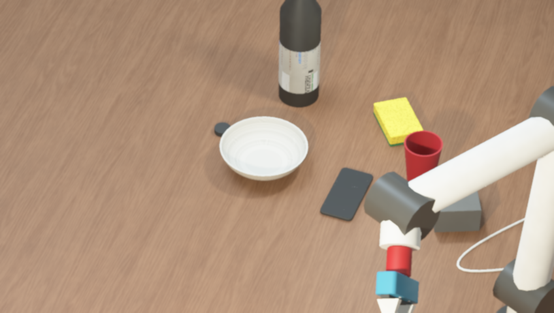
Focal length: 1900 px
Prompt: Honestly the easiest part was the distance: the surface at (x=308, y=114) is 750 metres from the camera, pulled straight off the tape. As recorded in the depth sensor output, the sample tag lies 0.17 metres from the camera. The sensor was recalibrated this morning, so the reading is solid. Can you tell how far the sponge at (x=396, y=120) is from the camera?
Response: 4.04 metres

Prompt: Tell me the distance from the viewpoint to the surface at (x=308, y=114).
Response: I think there's been a mix-up: it looks like 4.1 metres, not 750 metres.

